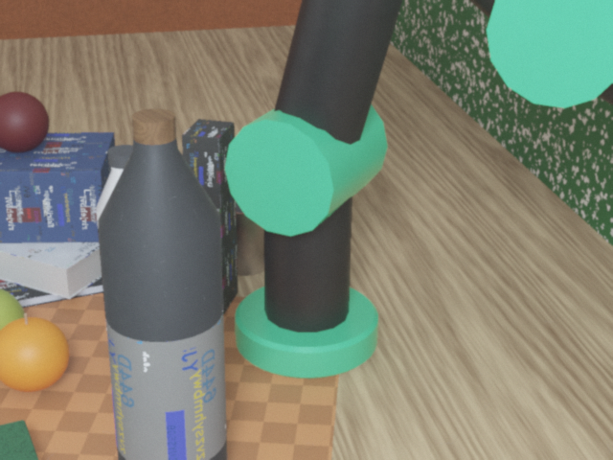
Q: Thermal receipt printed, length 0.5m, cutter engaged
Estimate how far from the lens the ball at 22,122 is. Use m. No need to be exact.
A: 1.12
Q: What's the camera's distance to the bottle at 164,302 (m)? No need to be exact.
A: 0.74
